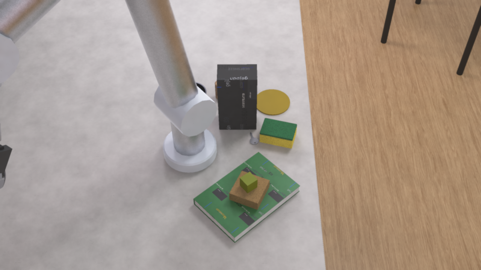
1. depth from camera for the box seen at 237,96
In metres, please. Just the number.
1.49
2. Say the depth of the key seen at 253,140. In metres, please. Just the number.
1.56
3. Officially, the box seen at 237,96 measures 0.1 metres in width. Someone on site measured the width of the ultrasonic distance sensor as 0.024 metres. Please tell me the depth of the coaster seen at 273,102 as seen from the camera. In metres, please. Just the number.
1.67
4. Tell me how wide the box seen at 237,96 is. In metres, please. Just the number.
0.1
